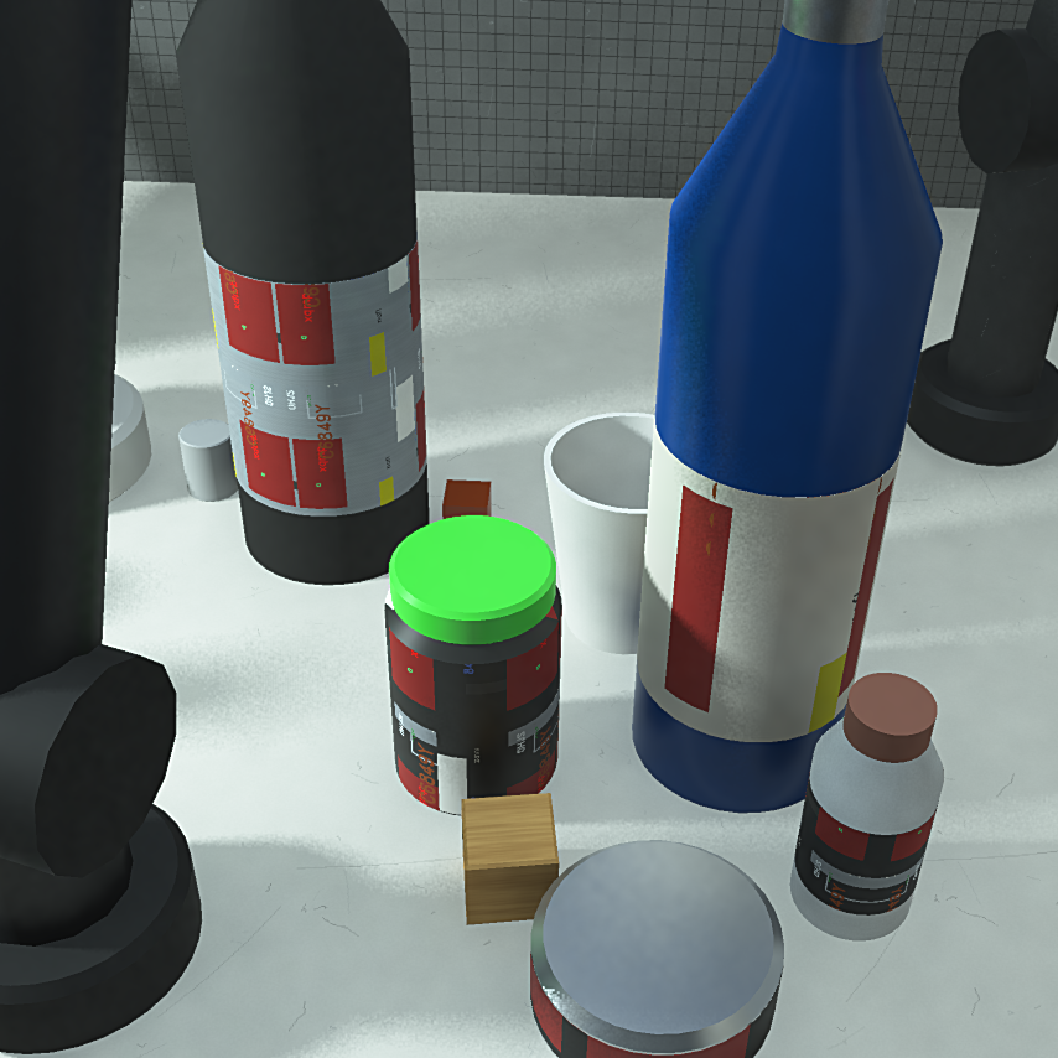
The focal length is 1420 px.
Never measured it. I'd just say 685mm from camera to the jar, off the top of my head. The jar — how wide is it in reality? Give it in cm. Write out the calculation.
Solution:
Depth ≈ 51.7 cm
Opposite edges: (388, 665), (560, 665)
Size in the image = 560 - 388 = 172 px
Physical size = depth · size in the image / focal length = 51.7 · 172 / 1420 = 6.3 cm
